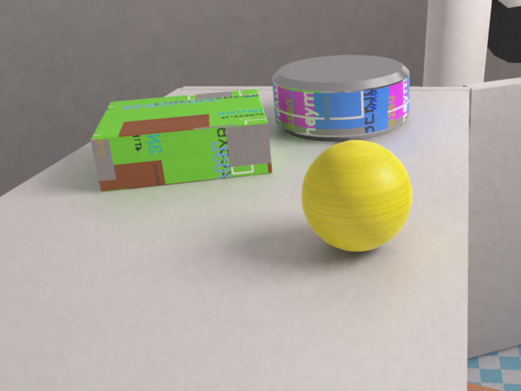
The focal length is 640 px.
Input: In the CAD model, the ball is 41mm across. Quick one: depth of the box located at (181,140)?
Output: Measured from the camera, the box located at (181,140) is 318mm away.
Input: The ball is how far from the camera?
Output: Along the camera's viewing axis, the ball is 228mm out.
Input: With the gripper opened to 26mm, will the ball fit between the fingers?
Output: No
